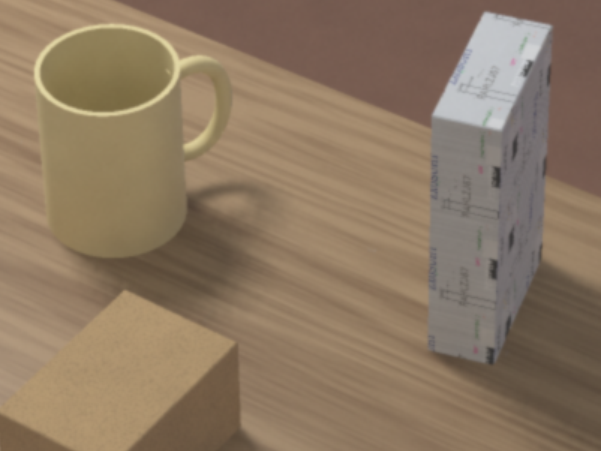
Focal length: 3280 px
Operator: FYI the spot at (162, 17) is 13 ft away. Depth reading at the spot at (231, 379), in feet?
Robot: 7.1 ft
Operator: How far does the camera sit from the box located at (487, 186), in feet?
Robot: 7 ft
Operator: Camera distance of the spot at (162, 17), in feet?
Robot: 13 ft
